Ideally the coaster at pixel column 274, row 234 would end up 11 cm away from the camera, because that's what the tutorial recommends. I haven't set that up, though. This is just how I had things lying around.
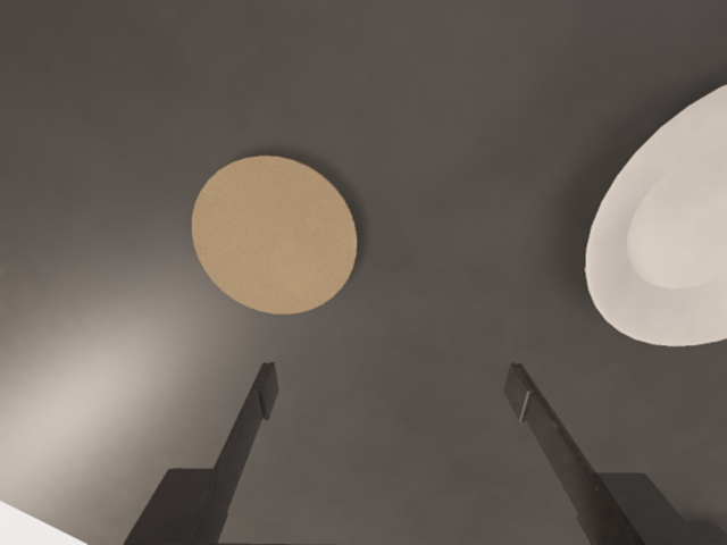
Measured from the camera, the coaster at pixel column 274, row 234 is 17.4 cm away.
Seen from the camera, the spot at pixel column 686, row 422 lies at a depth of 23.5 cm.
